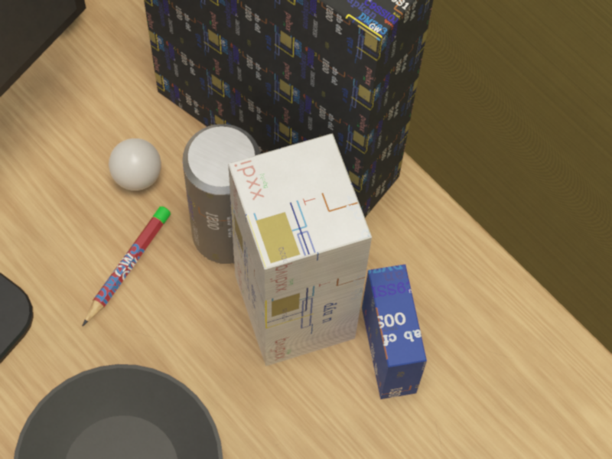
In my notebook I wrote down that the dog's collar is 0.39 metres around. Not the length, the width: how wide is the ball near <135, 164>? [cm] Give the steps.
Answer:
Distance from the camera ≈ 107.5 cm
Opposite edges: (109, 164), (161, 164)
Size in pixels = 161 - 109 = 52 px
Focal length ≈ 1430 px
Real size = distance from the camera · size in pixels / focal length = 107.5 · 52 / 1430 = 3.9 cm
